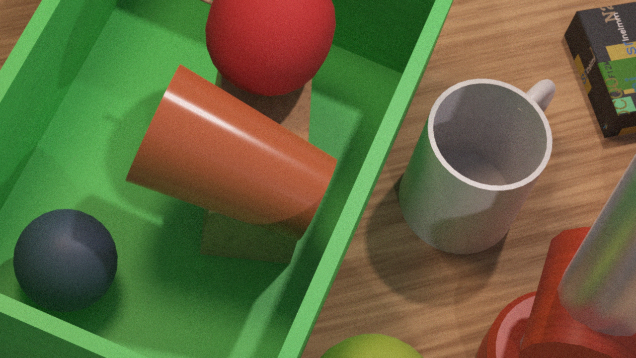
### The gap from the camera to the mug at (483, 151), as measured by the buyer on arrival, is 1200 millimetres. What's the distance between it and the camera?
The camera is 1200 millimetres from the mug at (483, 151).

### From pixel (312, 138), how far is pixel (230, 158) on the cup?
It comes to 182 millimetres.

